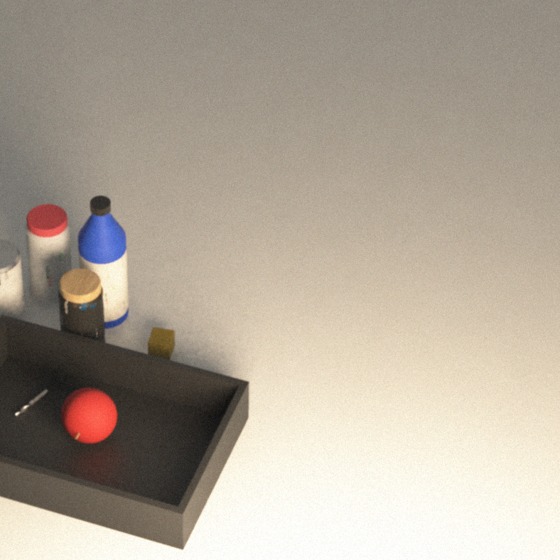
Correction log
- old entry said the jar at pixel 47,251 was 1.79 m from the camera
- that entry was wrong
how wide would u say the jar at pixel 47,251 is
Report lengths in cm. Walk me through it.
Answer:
Depth ≈ 360.3 cm
Opposite edges: (27, 254), (70, 252)
Size in pixels = √((70 - 27)² + (254 - 252)²) = 43 px
Focal length ≈ 2460 px
Actual size = depth · size in pixels / focal length = 360.3 · 43 / 2460 = 6.3 cm
